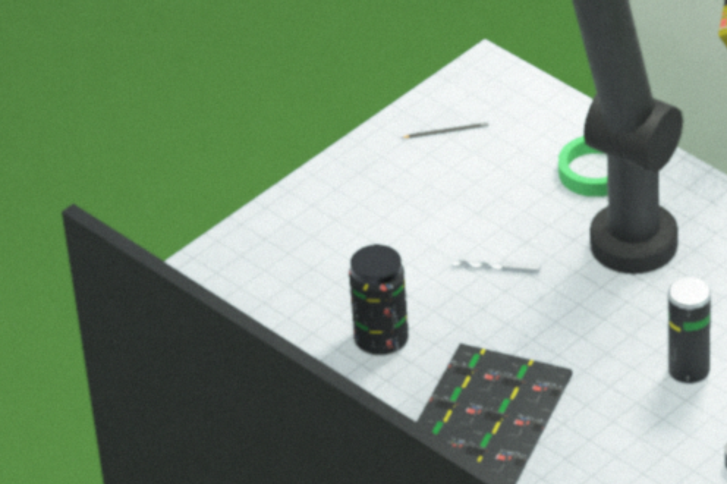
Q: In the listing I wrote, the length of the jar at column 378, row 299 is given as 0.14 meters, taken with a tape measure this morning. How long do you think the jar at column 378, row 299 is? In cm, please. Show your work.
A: Physical span = 14.0 cm (your figure)
Answer: 14.0 cm
